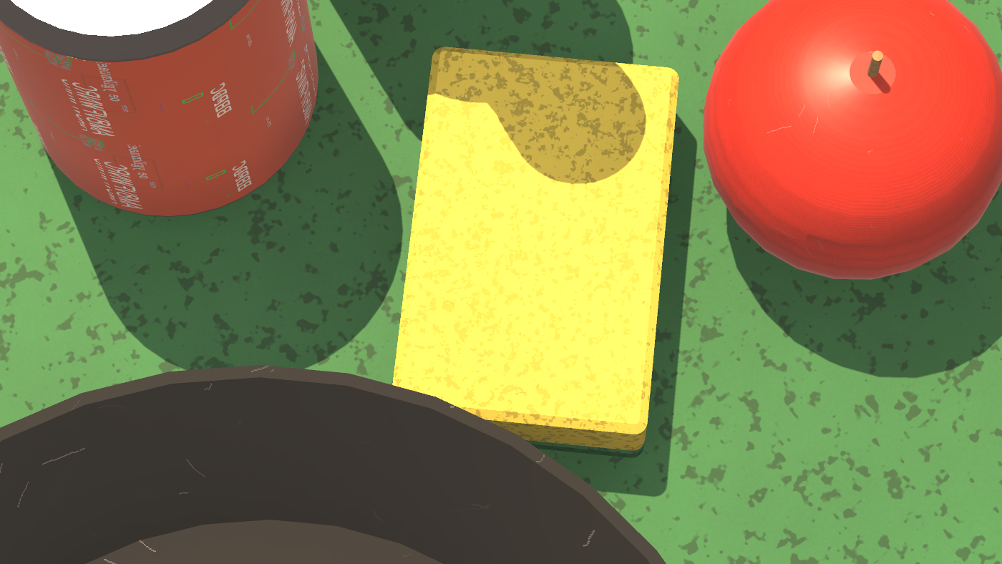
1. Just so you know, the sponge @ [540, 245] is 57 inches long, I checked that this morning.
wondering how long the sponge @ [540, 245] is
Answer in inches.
57 inches can't be right. It looks like about 3.8 inches.
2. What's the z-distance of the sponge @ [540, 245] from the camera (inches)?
roughly 27.2 inches
